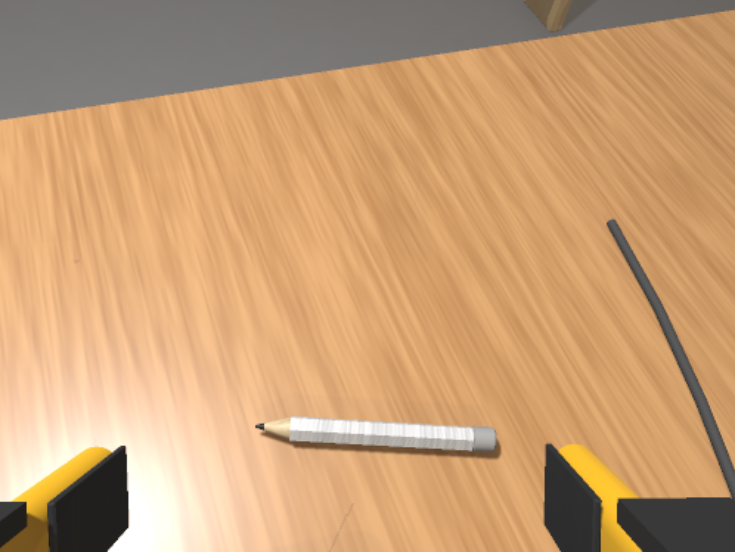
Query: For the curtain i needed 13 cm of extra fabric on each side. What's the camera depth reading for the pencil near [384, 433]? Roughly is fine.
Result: About 24 cm.
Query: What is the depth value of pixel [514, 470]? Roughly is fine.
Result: About 25 cm.
